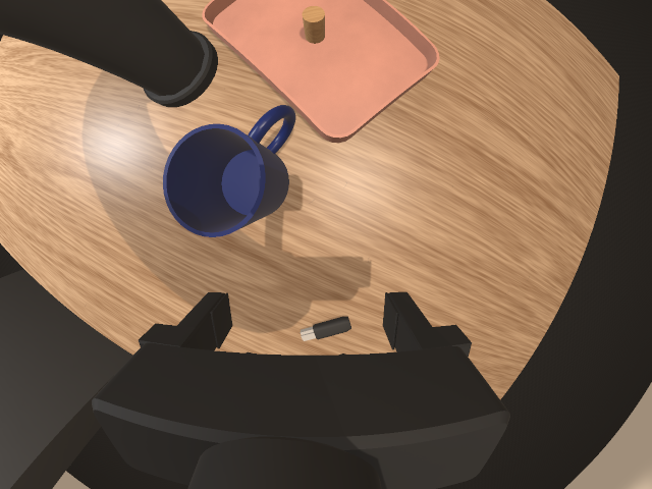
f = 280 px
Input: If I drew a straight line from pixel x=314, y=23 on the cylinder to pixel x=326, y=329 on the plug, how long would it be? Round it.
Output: 30 centimetres
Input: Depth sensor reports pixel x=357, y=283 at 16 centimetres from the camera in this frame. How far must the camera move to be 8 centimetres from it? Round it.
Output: 8 centimetres
